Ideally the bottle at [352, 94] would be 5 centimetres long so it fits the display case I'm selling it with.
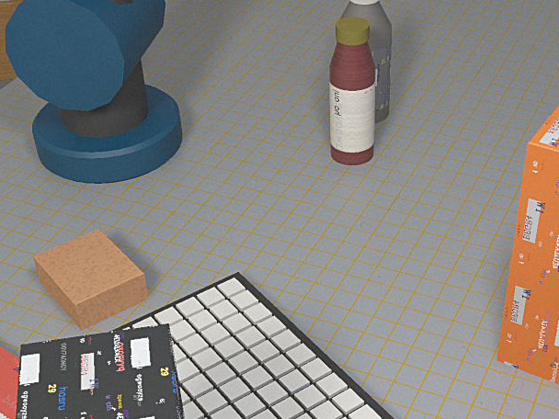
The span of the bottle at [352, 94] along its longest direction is 14 centimetres.
